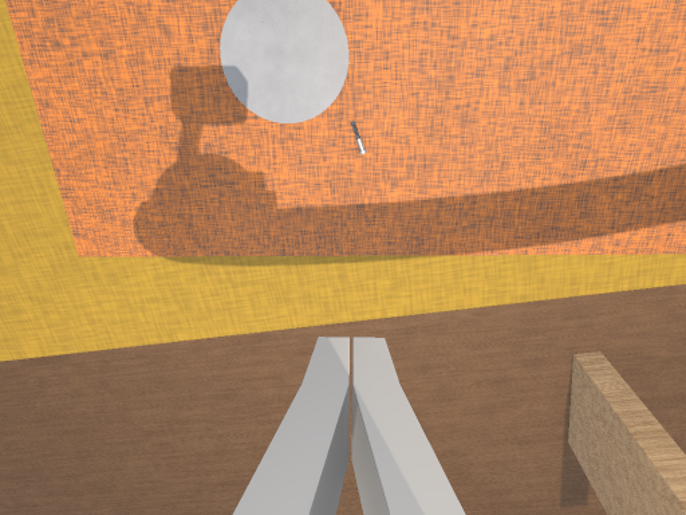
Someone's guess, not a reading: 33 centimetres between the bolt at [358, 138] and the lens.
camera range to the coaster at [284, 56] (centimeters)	35.3
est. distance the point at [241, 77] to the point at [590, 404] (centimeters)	150.1
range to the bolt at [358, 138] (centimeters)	37.5
